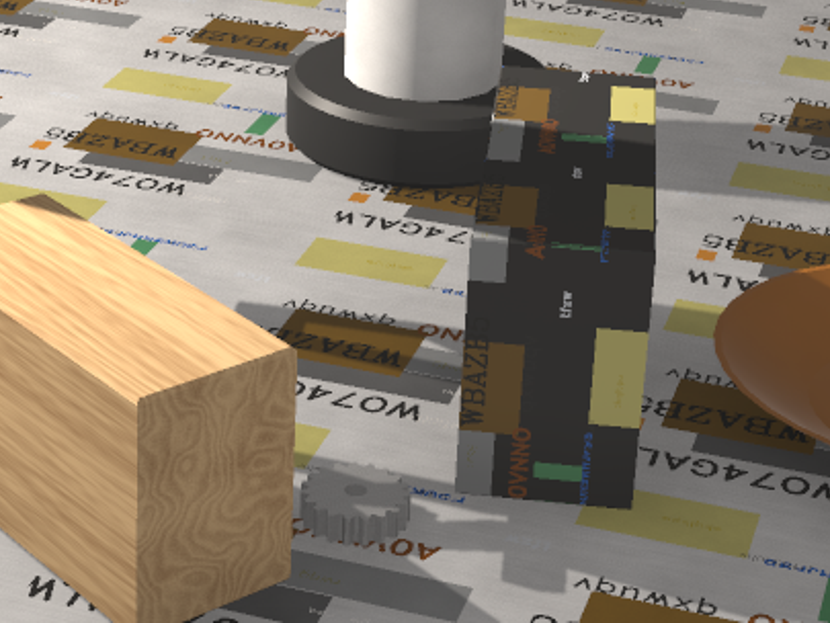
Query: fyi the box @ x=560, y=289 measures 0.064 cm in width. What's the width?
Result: About 0.064 m, going by the photo. Is 0.064 cm a typo?
